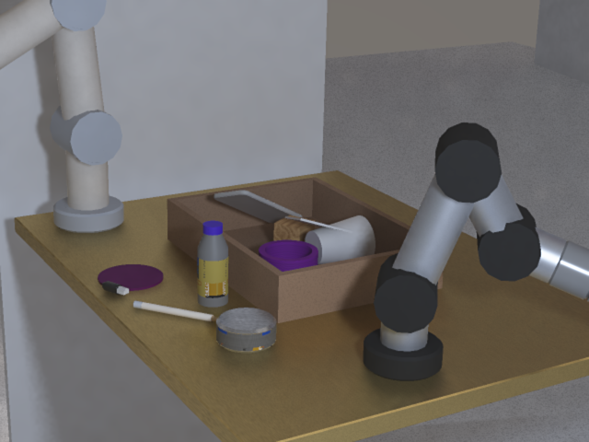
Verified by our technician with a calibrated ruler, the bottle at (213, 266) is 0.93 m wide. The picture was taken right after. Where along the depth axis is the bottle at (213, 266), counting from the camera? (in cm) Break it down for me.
0.93 m can't be right, so I'll go by the picture.
True span ≈ 4.6 cm
Edges: (197, 264), (227, 264)
Span in the image = 227 - 197 = 30 px
Focal length ≈ 1140 px
Distance from the camera = focal length * true span / span in the image = 1140 * 4.6 / 30 = 174.8 cm
